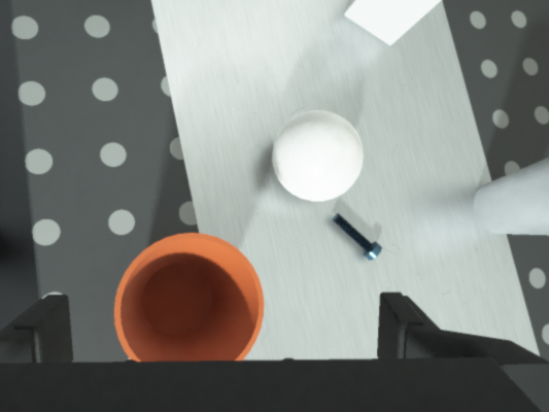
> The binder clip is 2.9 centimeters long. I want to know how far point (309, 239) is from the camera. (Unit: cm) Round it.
38 centimeters
